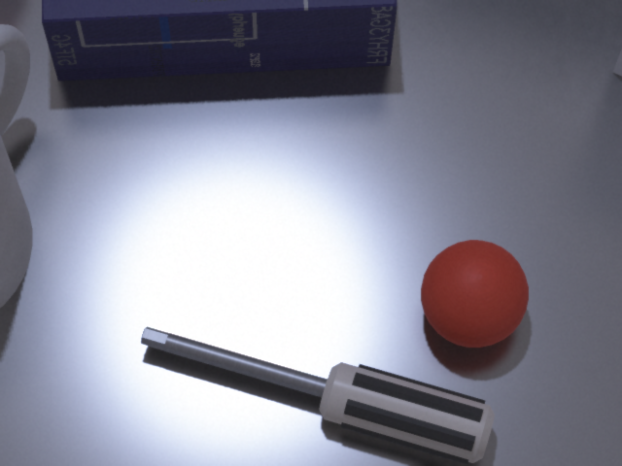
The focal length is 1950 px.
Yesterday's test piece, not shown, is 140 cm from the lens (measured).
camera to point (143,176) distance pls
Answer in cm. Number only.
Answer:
81.4
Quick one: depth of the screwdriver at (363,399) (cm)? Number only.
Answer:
75.8
